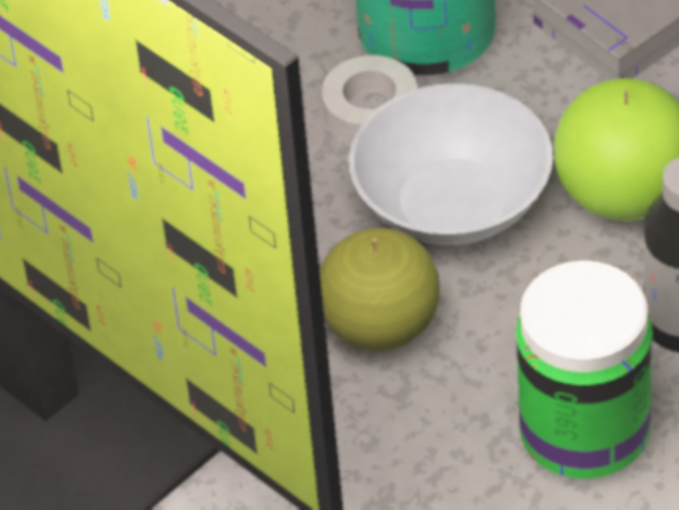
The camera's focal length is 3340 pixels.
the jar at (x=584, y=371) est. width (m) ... 0.07
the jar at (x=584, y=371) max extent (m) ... 0.12
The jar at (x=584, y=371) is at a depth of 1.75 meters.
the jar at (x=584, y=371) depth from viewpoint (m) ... 1.75
